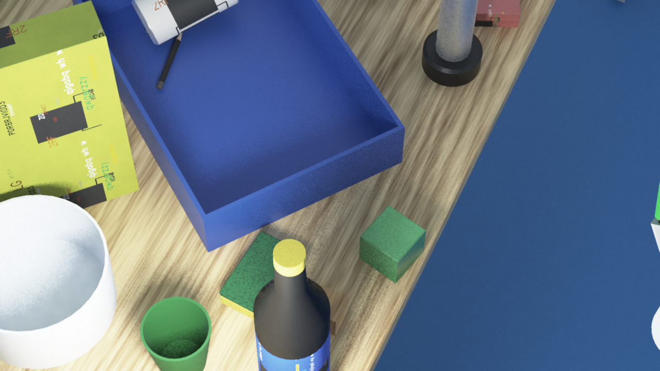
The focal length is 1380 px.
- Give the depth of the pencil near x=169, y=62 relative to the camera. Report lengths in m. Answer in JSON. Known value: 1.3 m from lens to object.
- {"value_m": 1.3}
